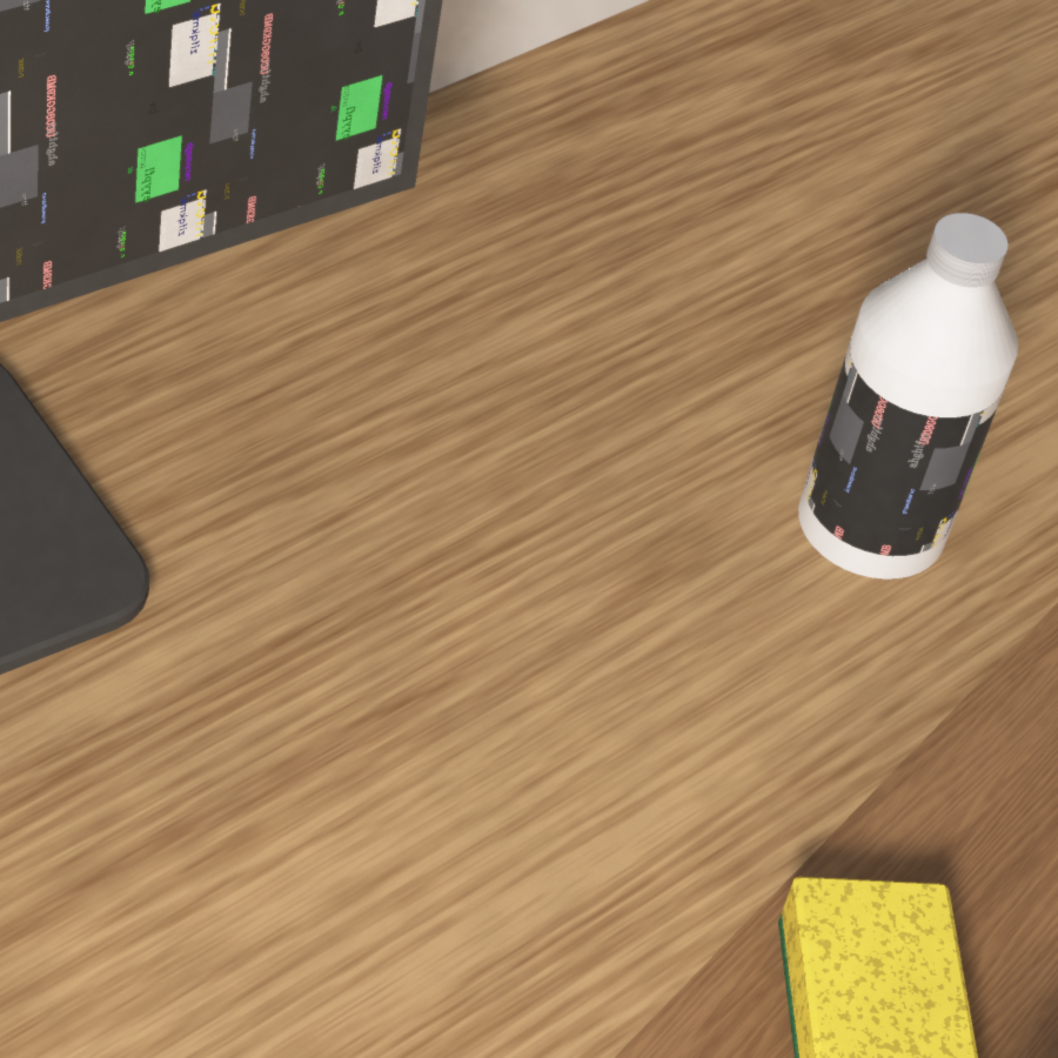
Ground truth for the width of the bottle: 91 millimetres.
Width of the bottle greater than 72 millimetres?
Yes
